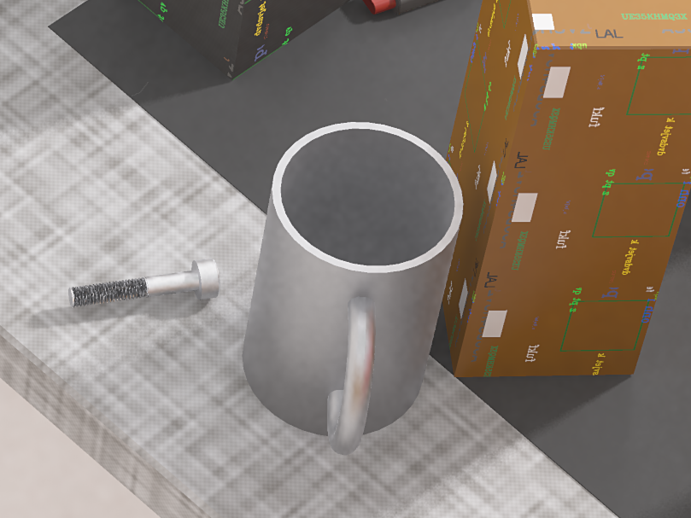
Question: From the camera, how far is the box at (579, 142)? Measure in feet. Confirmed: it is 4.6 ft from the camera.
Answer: 4.6

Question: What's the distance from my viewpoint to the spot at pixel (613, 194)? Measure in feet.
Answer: 4.7

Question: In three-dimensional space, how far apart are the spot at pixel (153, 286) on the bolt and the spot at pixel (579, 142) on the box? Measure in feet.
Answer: 0.6

